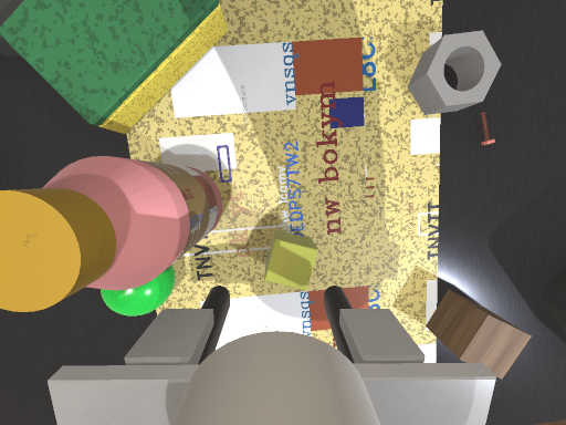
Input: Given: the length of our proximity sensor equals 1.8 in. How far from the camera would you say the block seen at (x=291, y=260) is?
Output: The block seen at (x=291, y=260) sits about 5.6 in away.
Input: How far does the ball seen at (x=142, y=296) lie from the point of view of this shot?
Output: Around 5.2 in.
